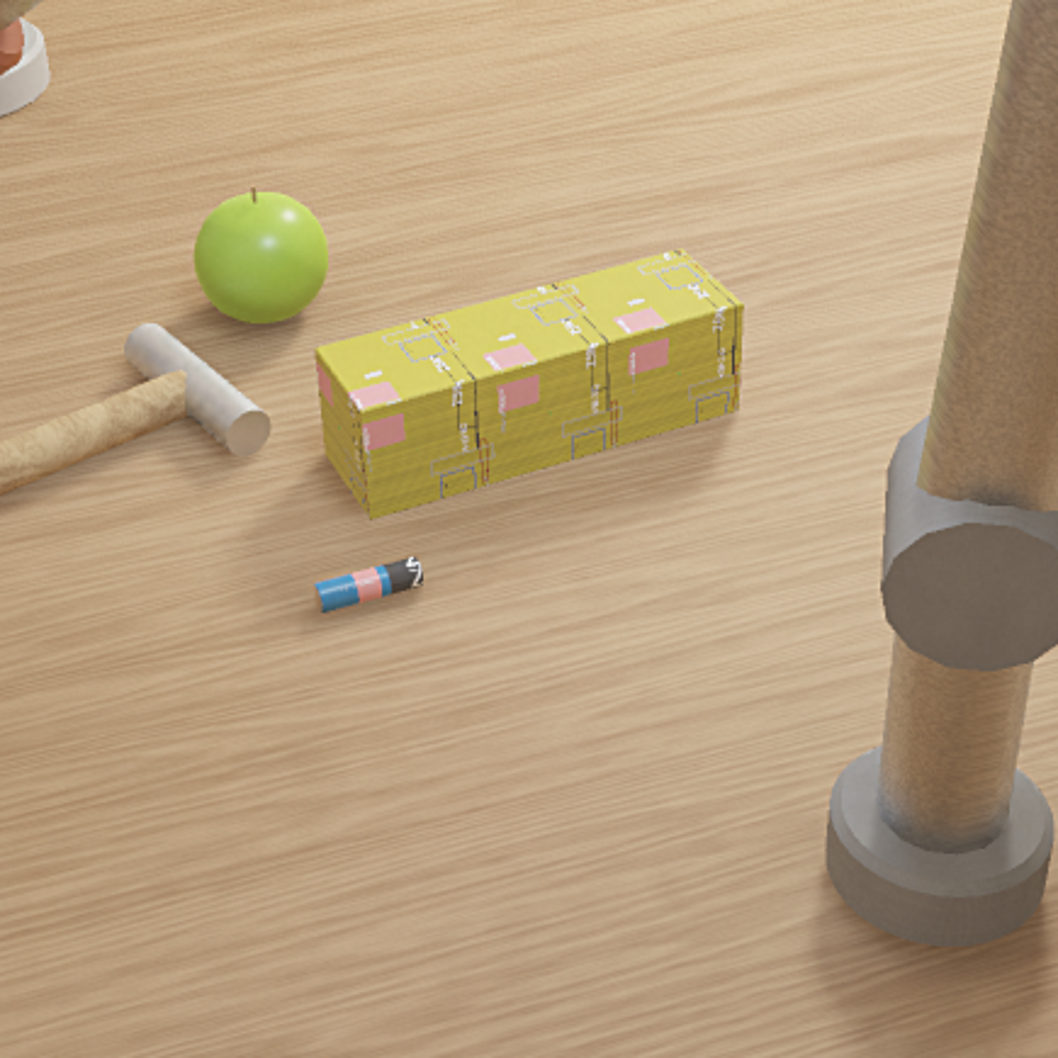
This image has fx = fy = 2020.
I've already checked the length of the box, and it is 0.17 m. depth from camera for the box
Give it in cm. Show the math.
Real size ≈ 17.0 cm, as given
Edges: (324, 439), (740, 326)
Size in the image = √((740 - 324)² + (439 - 326)²) = 431 px
Distance from the camera = focal length × real size / size in the image = 2020 × 17.0 / 431 = 79.7 cm
